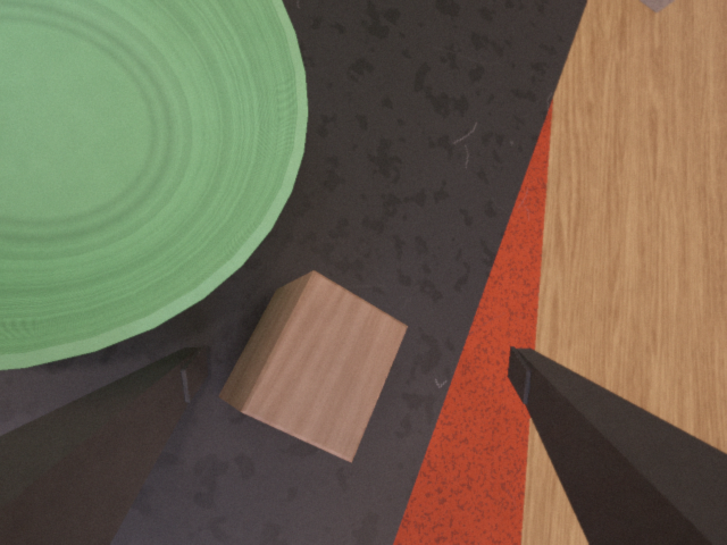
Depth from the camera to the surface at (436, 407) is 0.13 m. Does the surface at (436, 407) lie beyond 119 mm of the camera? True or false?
true
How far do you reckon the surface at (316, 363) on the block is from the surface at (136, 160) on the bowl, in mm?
64 mm
